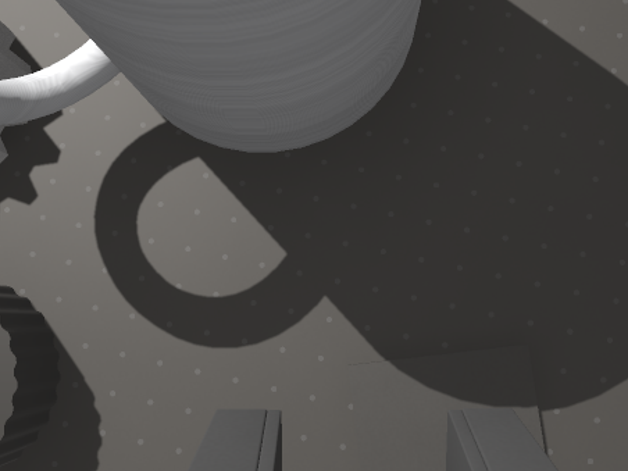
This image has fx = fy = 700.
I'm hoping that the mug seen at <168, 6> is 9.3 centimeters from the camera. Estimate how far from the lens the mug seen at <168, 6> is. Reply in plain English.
It's about 10 centimeters away.
